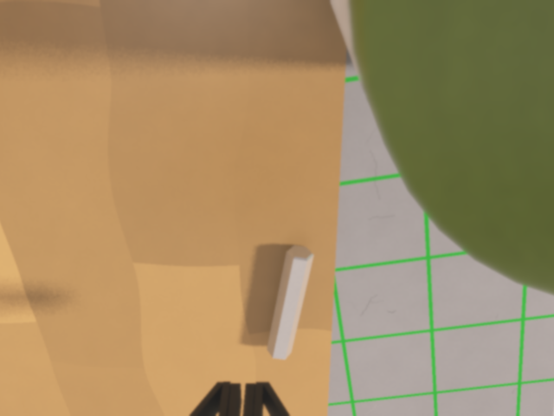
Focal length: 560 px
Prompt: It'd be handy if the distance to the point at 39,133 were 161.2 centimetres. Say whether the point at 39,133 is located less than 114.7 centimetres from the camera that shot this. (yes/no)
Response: yes

